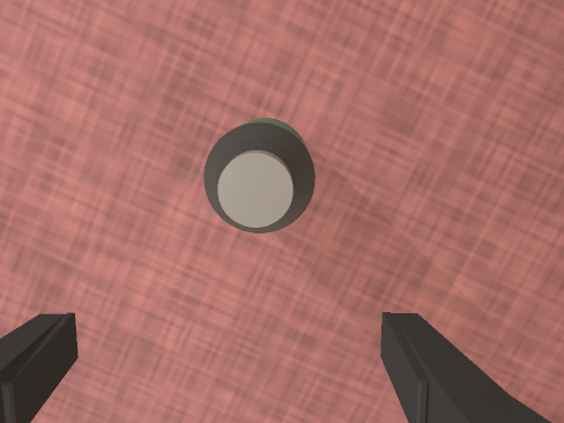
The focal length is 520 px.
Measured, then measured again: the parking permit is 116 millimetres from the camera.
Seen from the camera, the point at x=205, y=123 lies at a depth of 302 millimetres.
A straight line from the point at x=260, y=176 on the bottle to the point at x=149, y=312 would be 164 millimetres long.
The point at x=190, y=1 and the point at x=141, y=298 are 181 millimetres apart.
